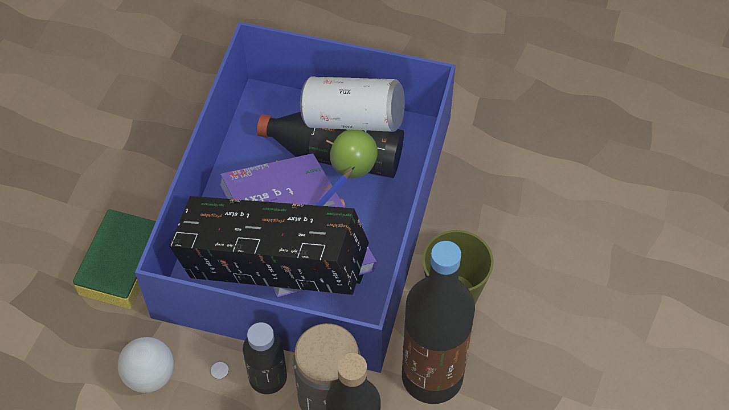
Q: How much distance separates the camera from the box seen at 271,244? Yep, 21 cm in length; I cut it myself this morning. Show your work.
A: Actual size = 21.0 cm, as given
Edges: (174, 233), (365, 252)
Apparent size = √((365 − 174)² + (252 − 233)²) = 192 px
Focal length ≈ 1180 px
Depth = focal length × actual size ÷ apparent size = 1180 × 21.0 ÷ 192 = 129.1 cm
